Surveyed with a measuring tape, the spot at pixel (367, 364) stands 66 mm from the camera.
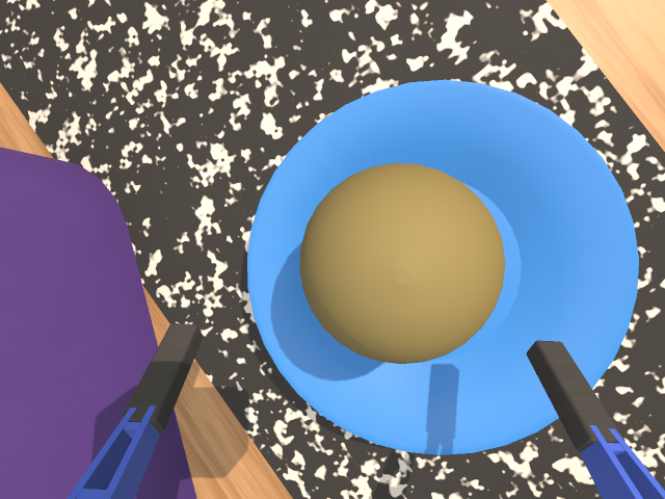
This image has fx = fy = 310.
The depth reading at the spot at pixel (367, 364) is 66 mm.
